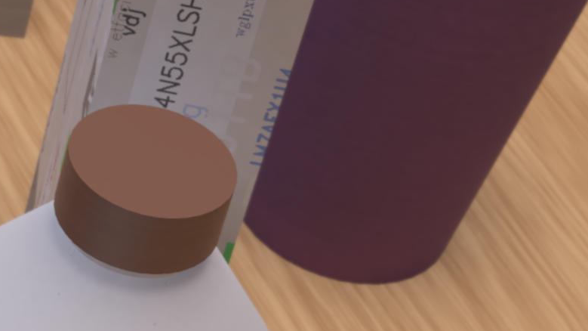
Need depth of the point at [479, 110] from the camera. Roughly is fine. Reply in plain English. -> Relative to the camera, the point at [479, 110] sits at a depth of 60 cm.
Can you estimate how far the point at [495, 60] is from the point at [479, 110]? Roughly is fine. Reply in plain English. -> In the real scene, the point at [479, 110] and the point at [495, 60] are separated by 2 cm, point to point.
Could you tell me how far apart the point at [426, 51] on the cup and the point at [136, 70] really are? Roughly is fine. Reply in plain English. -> The direct distance between the point at [426, 51] on the cup and the point at [136, 70] works out to 13 cm.
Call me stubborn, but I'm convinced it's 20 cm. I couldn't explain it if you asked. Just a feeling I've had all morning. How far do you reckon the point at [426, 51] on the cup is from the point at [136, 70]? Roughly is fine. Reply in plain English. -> The vector from the point at [426, 51] on the cup to the point at [136, 70] has a length of 13 cm.
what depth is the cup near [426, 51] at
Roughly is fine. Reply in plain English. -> The distance from the camera to the cup near [426, 51] is 59 cm.
